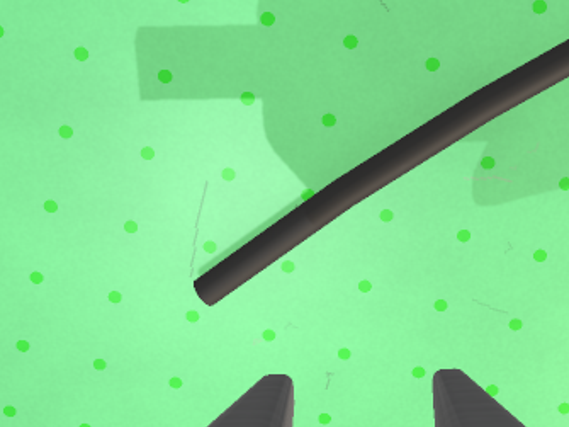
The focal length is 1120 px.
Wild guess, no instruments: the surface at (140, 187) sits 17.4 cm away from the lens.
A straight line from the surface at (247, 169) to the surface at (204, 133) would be 0.9 cm long.
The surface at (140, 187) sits 19.2 cm from the camera.
